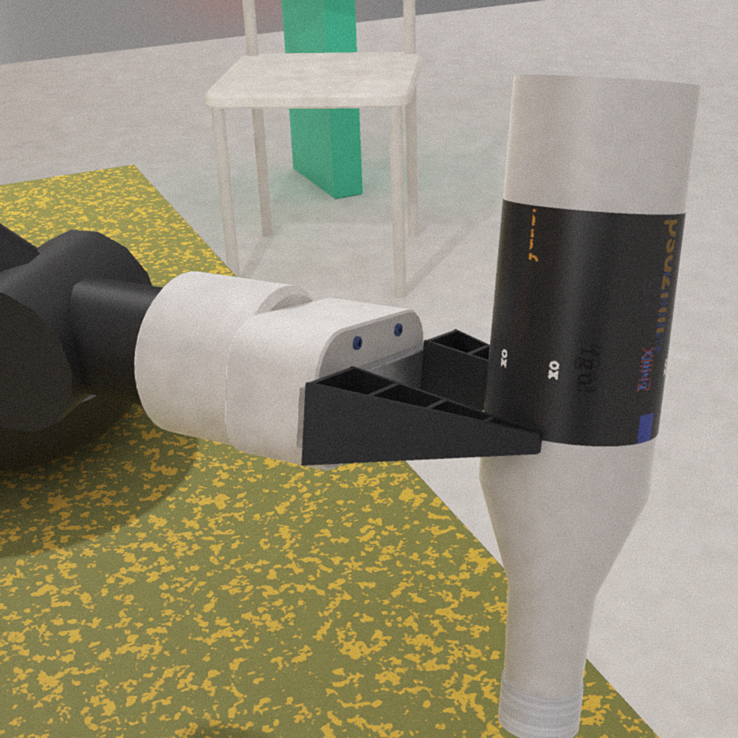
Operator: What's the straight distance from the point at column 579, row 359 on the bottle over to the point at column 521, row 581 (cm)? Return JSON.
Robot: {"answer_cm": 8.6}
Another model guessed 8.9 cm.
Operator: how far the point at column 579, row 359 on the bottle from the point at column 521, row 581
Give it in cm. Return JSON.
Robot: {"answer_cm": 8.6}
